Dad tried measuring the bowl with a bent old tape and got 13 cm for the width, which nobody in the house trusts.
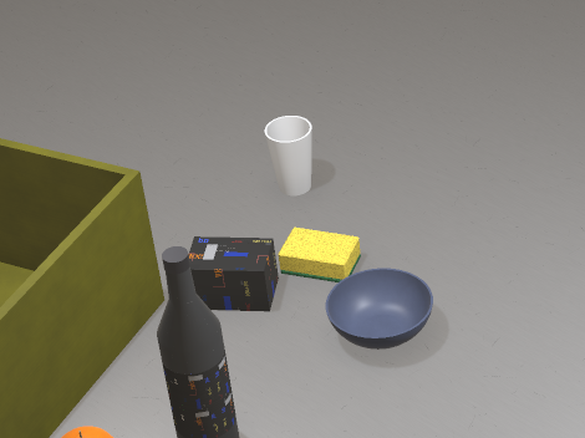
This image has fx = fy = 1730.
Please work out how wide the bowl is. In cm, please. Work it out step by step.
Depth ≈ 229.5 cm
Opposite edges: (326, 308), (431, 308)
Size in the image = 431 − 326 = 105 px
Actual size = depth × size in the image / focal length = 229.5 × 105 / 1730 = 13.9 cm
